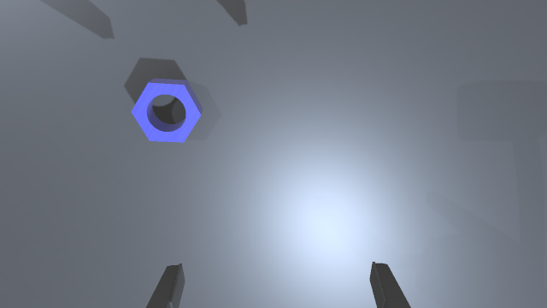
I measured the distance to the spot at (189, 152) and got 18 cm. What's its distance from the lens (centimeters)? 18
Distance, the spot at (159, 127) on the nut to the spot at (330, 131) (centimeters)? 7.9
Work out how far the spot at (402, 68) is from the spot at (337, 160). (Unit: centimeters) 5.3
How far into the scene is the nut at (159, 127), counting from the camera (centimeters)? 16.5
